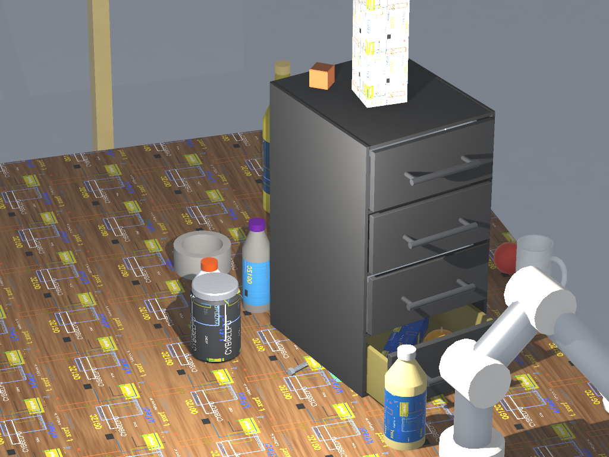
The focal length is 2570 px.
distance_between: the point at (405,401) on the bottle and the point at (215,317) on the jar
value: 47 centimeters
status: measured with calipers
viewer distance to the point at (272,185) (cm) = 502
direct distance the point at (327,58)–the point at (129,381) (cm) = 391
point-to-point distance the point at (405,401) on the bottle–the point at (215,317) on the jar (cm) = 47
